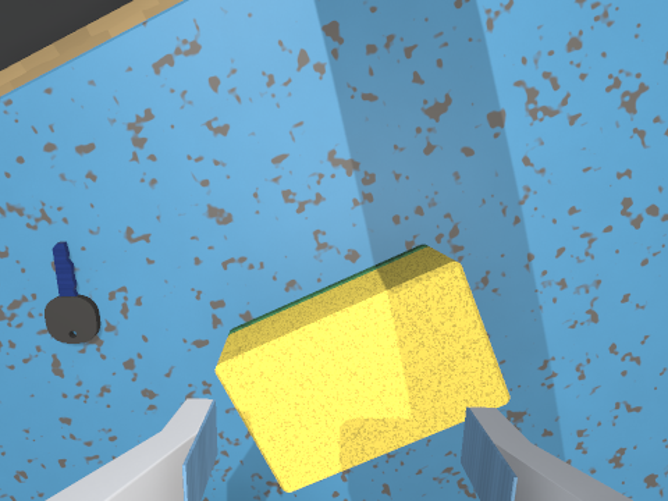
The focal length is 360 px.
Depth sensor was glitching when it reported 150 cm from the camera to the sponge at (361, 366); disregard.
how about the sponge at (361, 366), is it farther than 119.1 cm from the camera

no

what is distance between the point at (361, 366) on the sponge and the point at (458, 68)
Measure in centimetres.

14.3 cm

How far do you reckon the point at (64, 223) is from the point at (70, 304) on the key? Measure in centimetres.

4.1 cm

